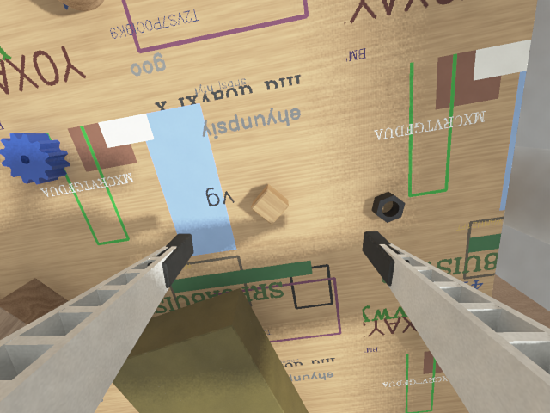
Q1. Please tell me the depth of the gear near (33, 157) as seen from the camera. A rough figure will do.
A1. 16 cm.

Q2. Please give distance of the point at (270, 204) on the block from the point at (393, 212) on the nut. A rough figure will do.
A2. 10 cm.

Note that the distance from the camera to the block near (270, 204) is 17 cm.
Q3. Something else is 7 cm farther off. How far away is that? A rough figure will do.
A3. 24 cm.

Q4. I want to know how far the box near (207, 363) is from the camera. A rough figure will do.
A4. 19 cm.

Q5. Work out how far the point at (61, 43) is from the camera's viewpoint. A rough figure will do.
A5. 15 cm.

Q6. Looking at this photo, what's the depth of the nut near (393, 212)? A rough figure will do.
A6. 18 cm.

